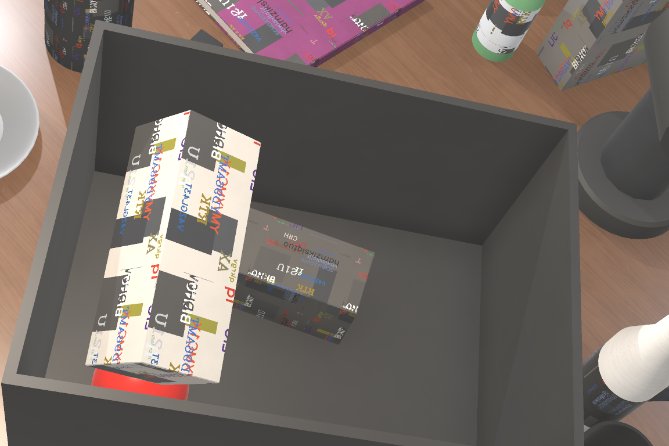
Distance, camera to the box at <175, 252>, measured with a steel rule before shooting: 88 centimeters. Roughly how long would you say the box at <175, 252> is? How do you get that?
Depth = 88.0 cm (as stated)
Opposite edges: (150, 381), (206, 117)
Span in pixels = sqrt((206 - 150)^2 + (381 - 117)^2) = 270 px
Focal length: about 1090 px
Actual span = depth * span in pixels / focal length = 88.0 * 270 / 1090 = 21.8 cm
